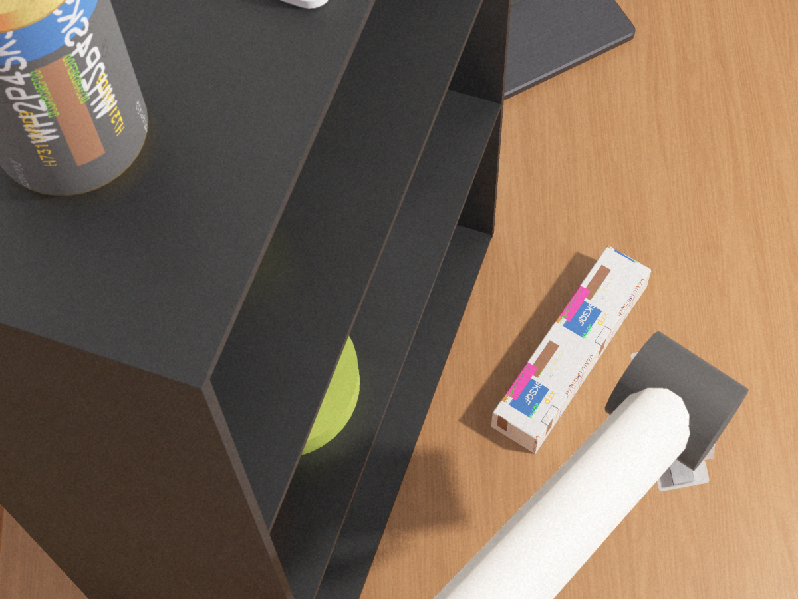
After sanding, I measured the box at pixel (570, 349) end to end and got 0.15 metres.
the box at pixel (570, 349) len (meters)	0.15
